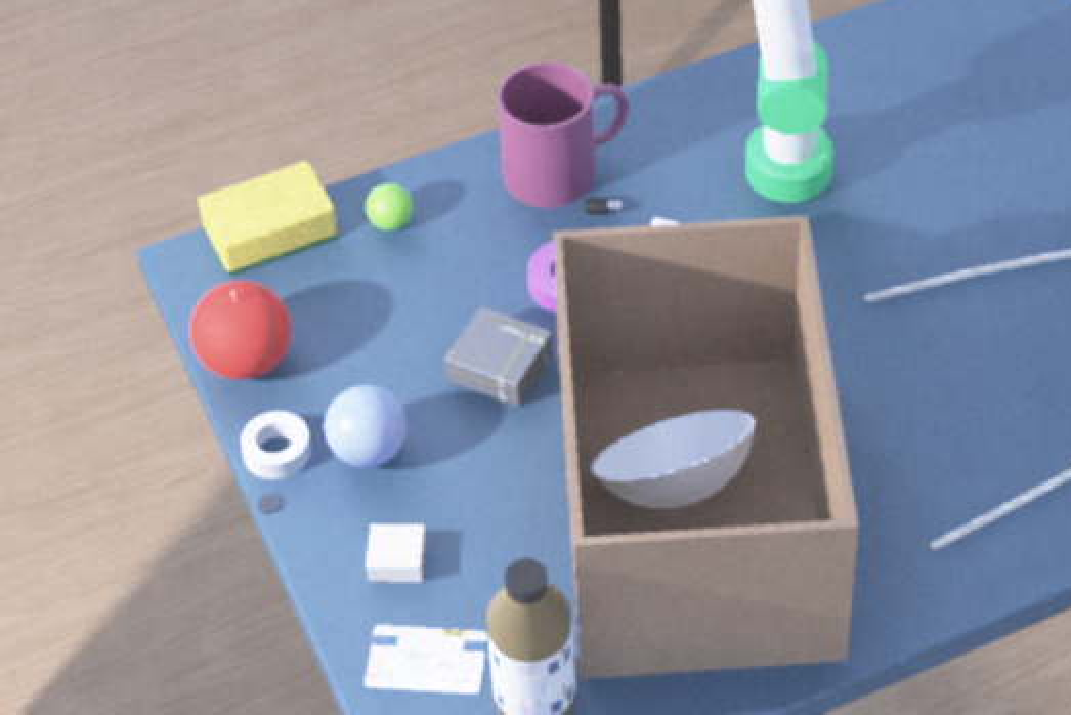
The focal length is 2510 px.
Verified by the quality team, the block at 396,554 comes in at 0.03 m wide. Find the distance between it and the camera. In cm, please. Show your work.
Physical size ~ 3.0 cm, as given
Opposite edges: (369, 553), (422, 553)
Apparent size = 422 - 369 = 53 px
Distance from the camera = focal length * physical size / apparent size = 2510 * 3.0 / 53 = 142.1 cm
